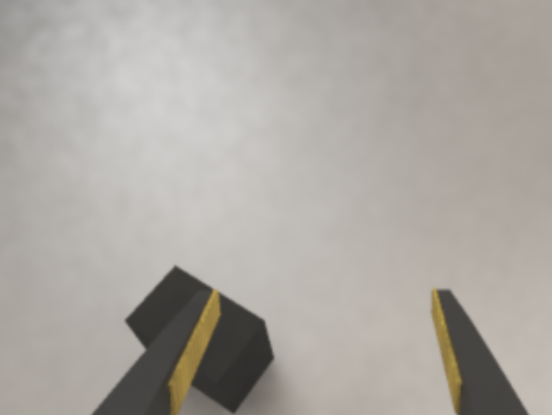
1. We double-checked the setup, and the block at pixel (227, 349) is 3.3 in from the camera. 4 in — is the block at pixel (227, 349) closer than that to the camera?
Yes
